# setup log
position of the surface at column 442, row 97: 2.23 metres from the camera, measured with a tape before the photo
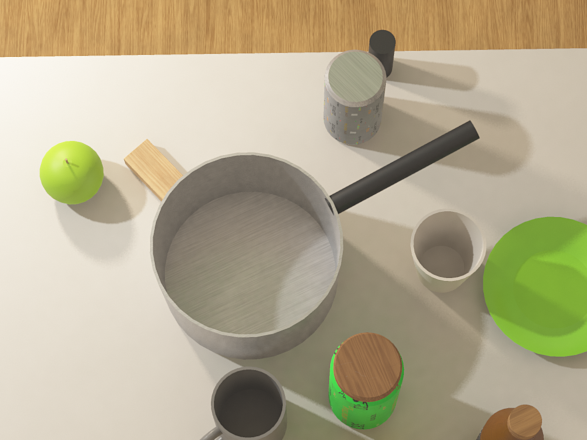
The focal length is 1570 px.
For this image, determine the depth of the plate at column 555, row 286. approximately 2.14 metres
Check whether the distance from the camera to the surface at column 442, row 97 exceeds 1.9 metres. yes
